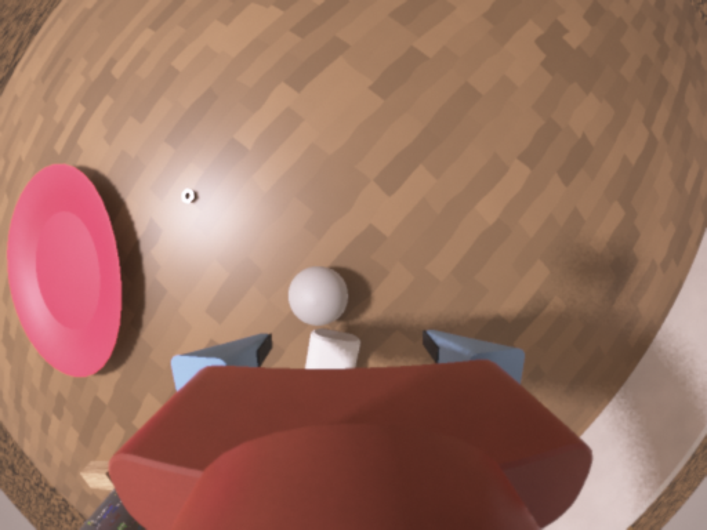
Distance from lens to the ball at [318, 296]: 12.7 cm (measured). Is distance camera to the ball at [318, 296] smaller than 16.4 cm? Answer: yes
